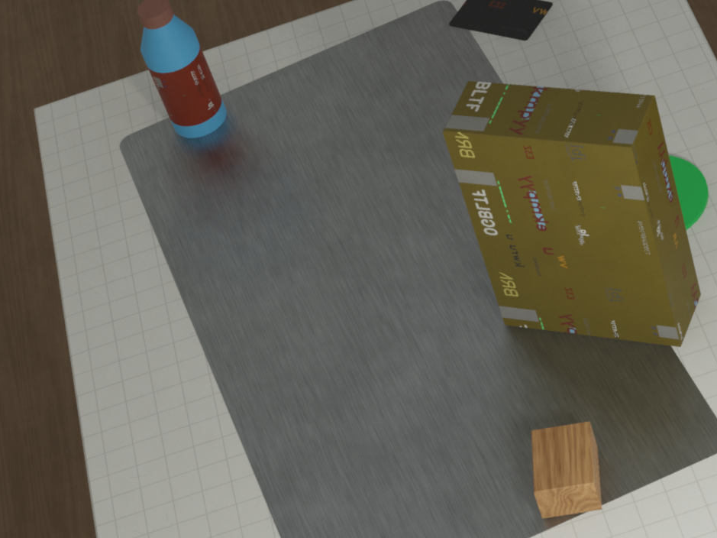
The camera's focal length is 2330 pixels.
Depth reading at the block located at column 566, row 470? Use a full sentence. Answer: The block located at column 566, row 470 is at a depth of 1.74m.
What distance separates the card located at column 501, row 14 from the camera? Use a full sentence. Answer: The range from the camera to the card located at column 501, row 14 is 2.17m.
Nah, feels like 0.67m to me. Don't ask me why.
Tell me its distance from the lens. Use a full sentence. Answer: The card located at column 501, row 14 has a depth from the camera of 2.17m.
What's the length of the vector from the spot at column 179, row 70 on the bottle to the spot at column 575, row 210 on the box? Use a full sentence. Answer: The segment joining the spot at column 179, row 70 on the bottle and the spot at column 575, row 210 on the box has a length of 0.5m.
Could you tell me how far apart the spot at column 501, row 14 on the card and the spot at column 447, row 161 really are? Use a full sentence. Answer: The direct distance between the spot at column 501, row 14 on the card and the spot at column 447, row 161 works out to 0.19m.
